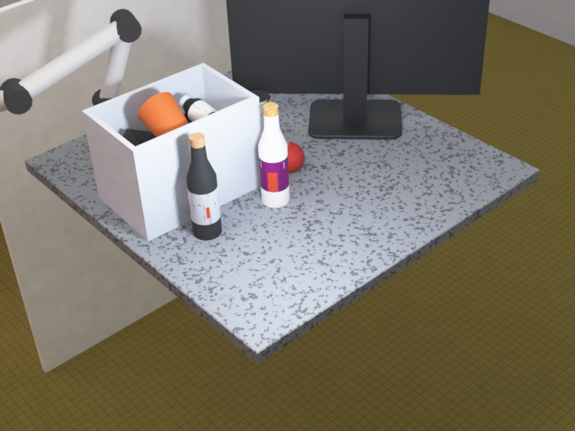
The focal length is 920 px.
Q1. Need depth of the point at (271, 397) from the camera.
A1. 269 centimeters

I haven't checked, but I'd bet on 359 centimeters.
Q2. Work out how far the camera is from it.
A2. 269 centimeters

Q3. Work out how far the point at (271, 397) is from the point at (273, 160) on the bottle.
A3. 104 centimeters

